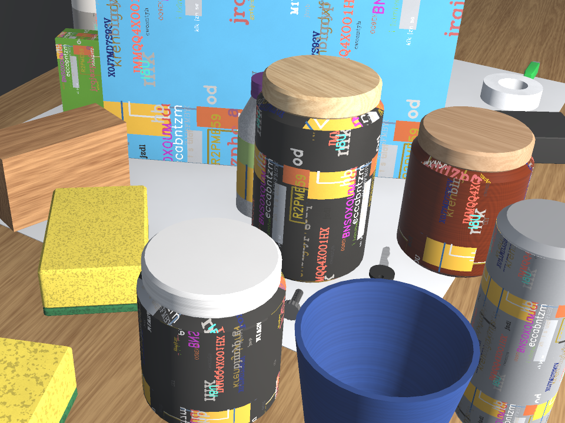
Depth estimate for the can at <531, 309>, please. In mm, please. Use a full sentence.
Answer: The distance from the camera to the can at <531, 309> is 367 mm.
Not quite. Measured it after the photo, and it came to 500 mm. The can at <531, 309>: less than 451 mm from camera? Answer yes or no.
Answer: No
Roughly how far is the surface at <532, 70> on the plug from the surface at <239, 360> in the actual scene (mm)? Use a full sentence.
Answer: Measured in 3D, the distance from the surface at <532, 70> on the plug to the surface at <239, 360> is 879 mm.
